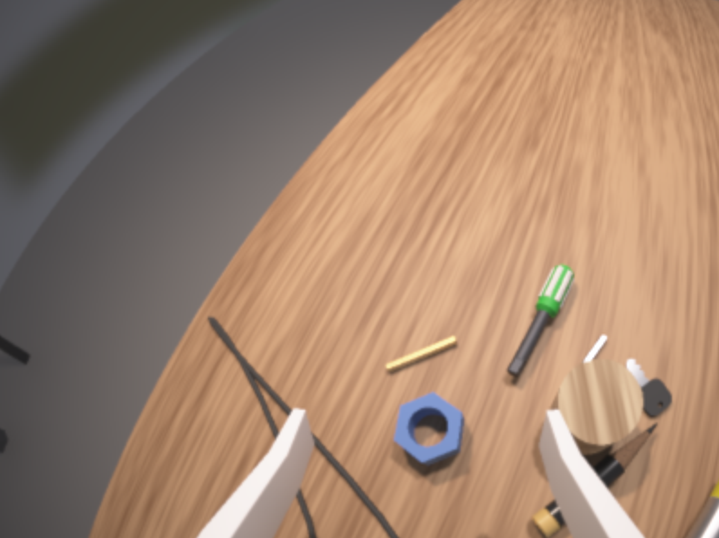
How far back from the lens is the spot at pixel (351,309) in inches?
Approx. 12 in.
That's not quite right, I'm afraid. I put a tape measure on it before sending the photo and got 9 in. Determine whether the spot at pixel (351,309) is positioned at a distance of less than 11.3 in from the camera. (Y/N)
Y.
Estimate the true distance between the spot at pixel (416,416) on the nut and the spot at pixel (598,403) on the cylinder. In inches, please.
Approx. 3.3 in.
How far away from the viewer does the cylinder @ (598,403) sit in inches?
Approx. 4.9 in.
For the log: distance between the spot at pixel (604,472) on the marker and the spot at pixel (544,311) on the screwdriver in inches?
Approx. 3.3 in.
